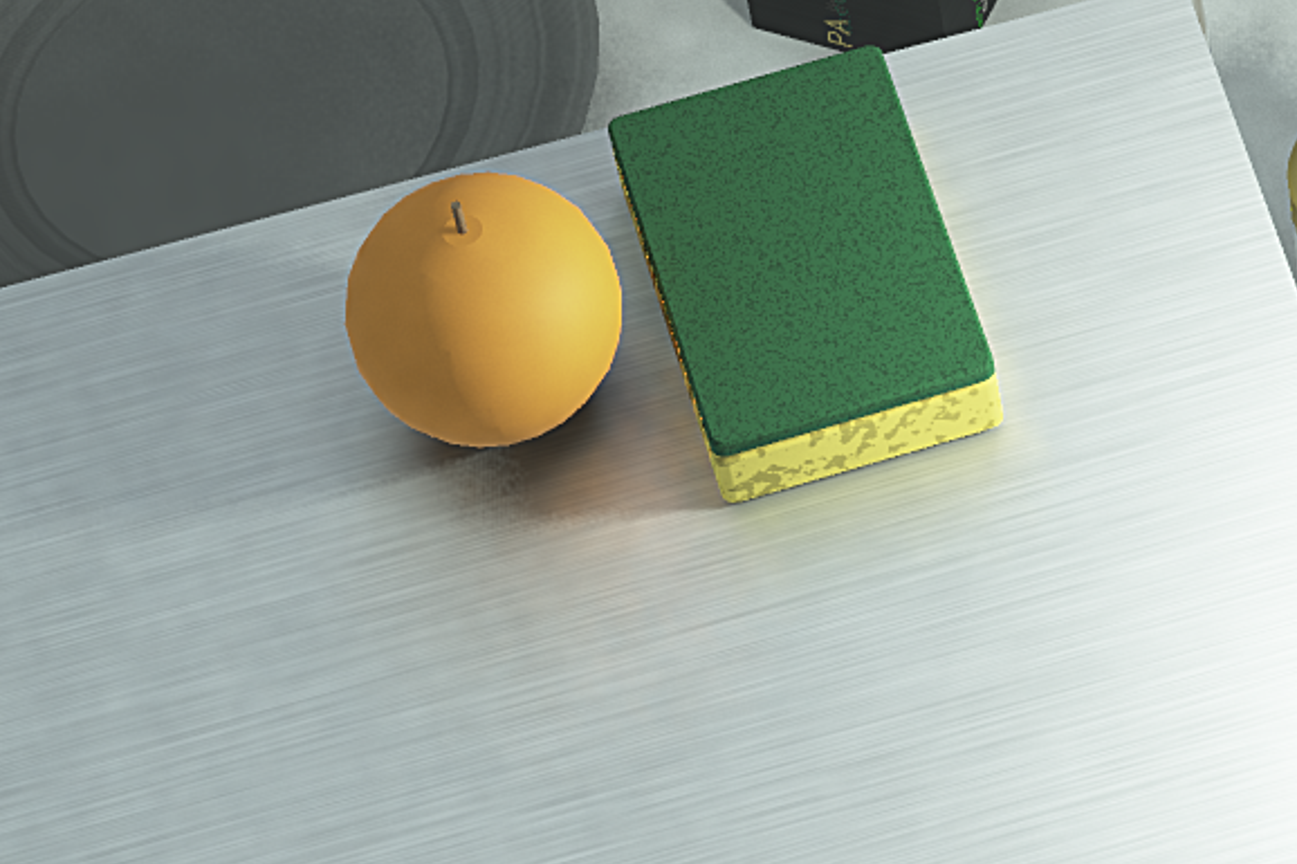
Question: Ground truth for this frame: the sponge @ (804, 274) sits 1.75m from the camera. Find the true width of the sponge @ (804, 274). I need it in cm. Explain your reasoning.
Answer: Depth ~ 175.0 cm, as given
Edge pixels: (666, 317), (945, 226)
Span in pixels = sqrt((945 - 666)**2 + (317 - 226)**2) = 293 px
Focal length ~ 6840 px
Physical span = depth * span in pixels / focal length = 175.0 * 293 / 6840 = 7.5 cm
